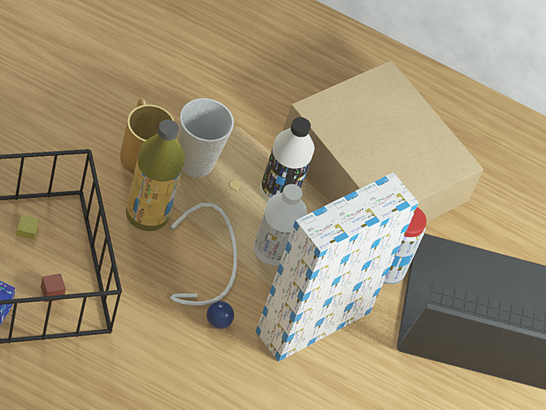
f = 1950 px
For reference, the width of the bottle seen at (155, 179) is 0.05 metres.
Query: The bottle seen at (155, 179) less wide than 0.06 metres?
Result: yes
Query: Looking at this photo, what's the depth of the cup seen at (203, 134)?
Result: around 2.33 metres
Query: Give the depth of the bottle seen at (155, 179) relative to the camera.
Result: around 2.18 metres
